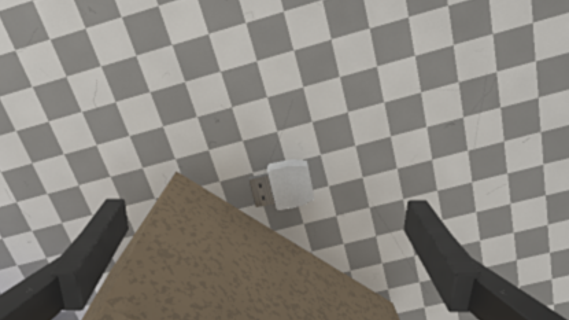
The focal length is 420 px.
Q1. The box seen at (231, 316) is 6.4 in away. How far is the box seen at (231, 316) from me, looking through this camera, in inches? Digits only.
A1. 6.4

